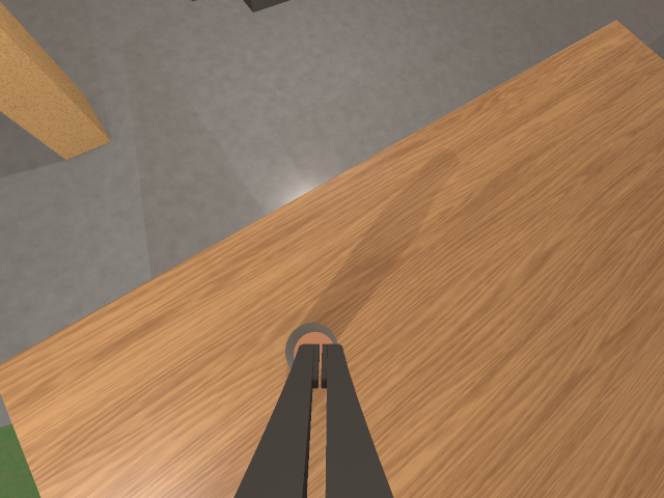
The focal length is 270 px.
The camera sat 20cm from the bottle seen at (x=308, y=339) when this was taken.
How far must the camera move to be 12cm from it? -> 8cm
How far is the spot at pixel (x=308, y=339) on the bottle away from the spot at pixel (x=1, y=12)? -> 163cm
